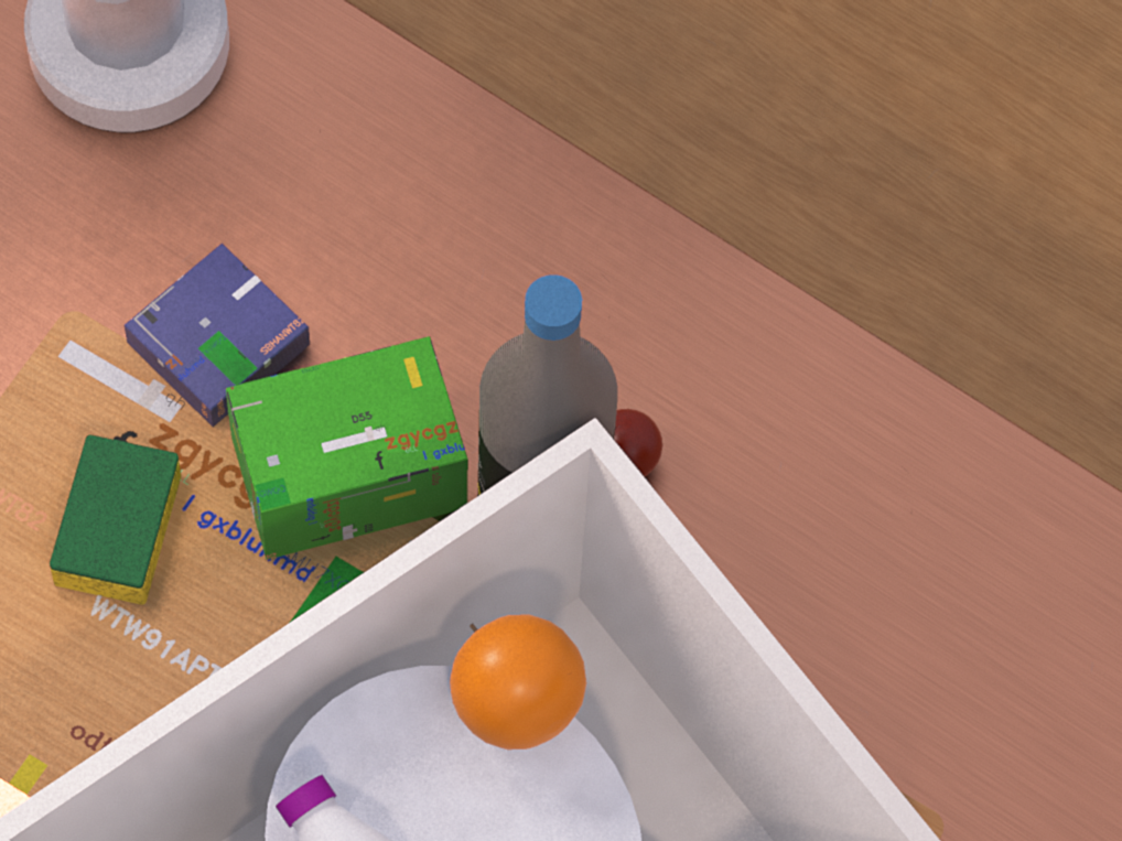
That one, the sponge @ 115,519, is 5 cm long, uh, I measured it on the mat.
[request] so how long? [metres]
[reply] 0.05
